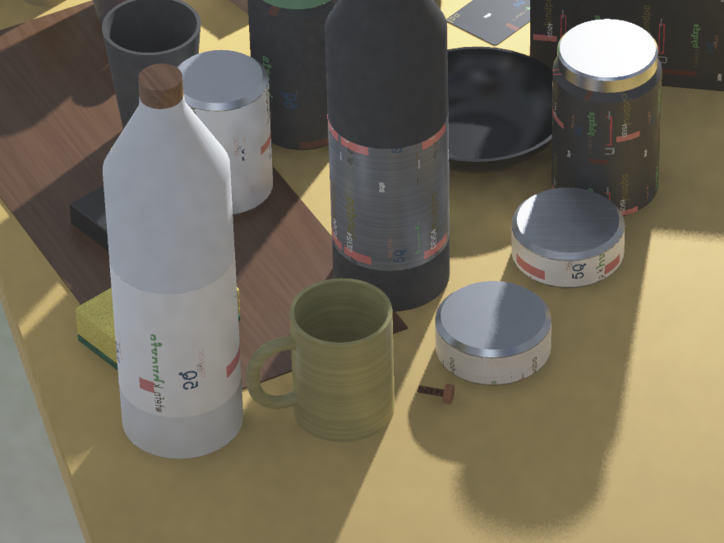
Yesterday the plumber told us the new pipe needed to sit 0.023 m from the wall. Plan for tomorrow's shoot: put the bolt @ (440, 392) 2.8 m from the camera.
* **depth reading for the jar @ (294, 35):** 3.22 m
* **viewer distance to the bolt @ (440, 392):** 3.07 m
